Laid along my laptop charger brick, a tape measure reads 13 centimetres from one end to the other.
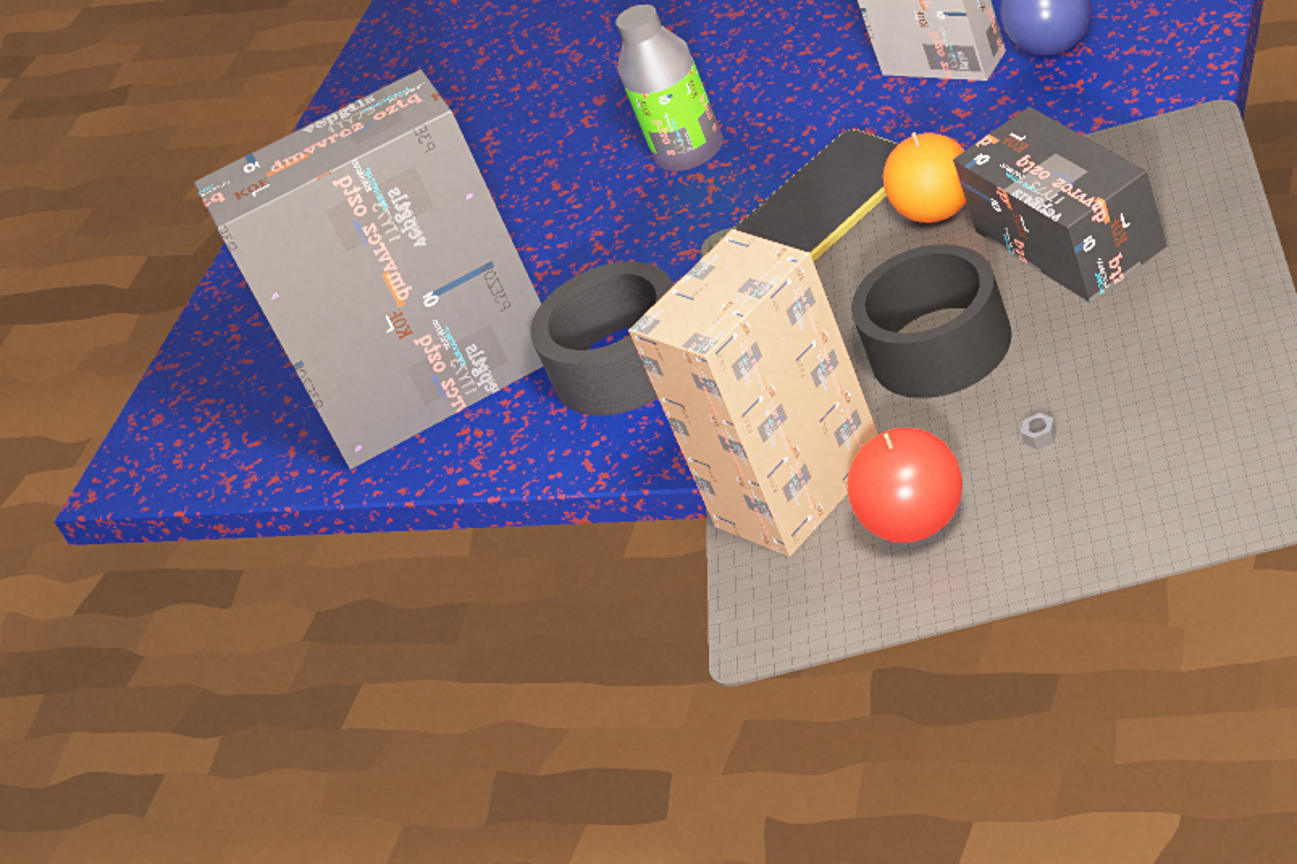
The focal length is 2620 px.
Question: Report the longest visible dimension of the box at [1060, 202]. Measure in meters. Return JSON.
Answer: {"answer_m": 0.14}

